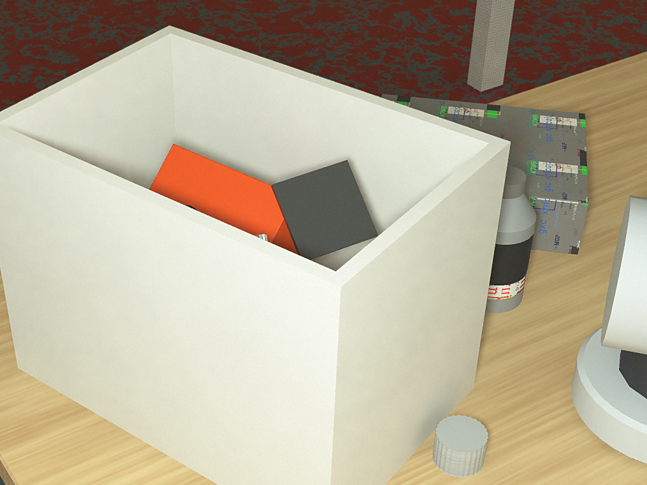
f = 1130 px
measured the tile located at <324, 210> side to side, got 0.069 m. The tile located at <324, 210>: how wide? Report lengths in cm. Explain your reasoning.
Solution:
True size = 6.9 cm, as given
There's nothing to calculate: the width is 6.9 cm.
